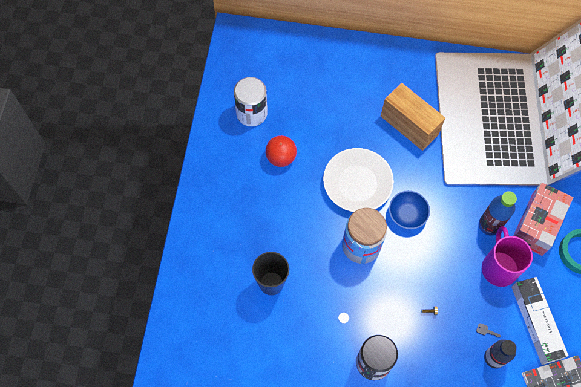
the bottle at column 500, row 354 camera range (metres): 1.51
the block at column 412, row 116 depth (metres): 1.72
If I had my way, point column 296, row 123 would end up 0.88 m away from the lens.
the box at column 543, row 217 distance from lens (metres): 1.65
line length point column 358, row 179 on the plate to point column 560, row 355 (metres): 0.57
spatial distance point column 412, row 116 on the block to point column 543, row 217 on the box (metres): 0.36
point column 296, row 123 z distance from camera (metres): 1.81
